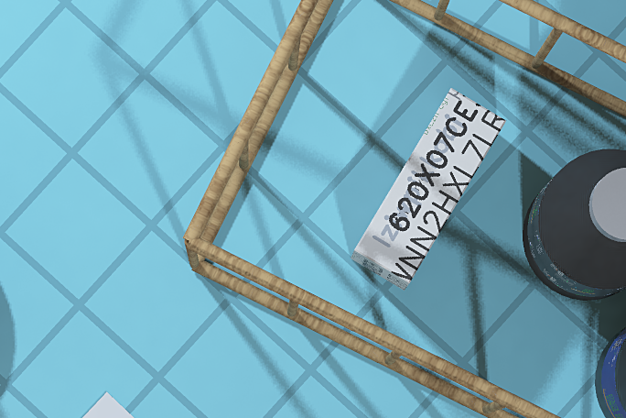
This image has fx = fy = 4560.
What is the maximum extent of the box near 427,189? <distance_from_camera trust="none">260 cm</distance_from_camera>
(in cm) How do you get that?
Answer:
Distance ≈ 205.1 cm
Opposite edges: (377, 274), (478, 105)
Apparent span = √((478 - 377)² + (274 - 105)²) = 197 px
Actual span = distance · apparent span / focal length = 205.1 · 197 / 4560 = 8.9 cm
